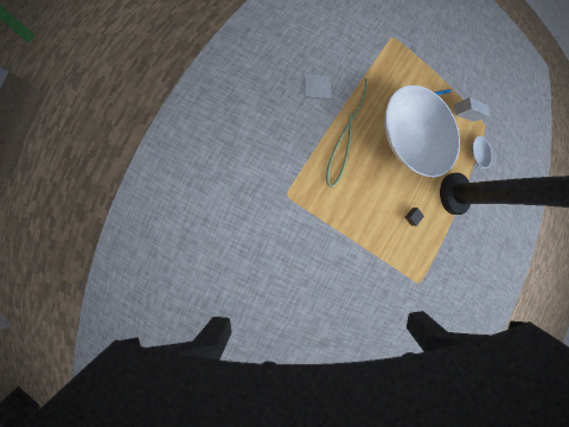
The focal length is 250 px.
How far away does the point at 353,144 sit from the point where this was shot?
approximately 424 millimeters
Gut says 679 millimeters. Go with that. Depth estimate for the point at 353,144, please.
approximately 424 millimeters
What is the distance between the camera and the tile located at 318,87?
approximately 410 millimeters
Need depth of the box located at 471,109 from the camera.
approximately 404 millimeters
